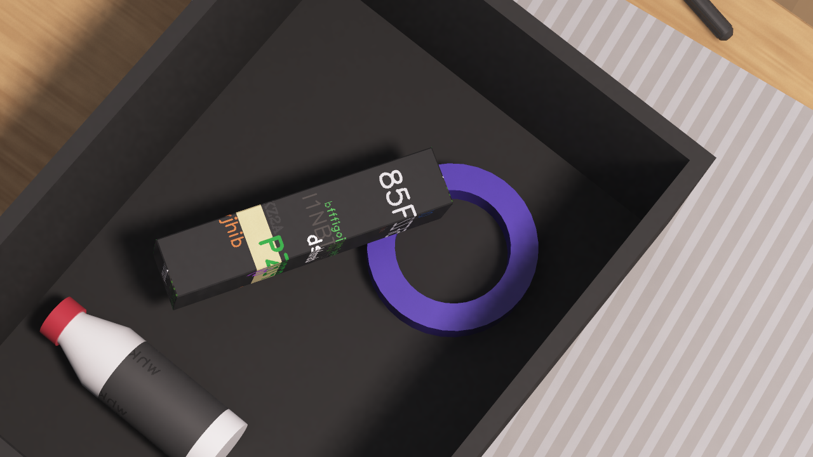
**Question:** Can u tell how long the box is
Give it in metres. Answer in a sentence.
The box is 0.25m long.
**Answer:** The span of the box along its longest direction is 0.25m.

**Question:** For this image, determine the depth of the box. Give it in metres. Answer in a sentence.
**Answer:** The distance between the lens and the box is 1.67m.

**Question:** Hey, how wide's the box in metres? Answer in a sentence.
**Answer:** The width across the box works out to 0.06m.

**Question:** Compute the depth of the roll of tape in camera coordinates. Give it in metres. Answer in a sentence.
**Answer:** Relative to the camera, the roll of tape sits at a depth of 1.74m.

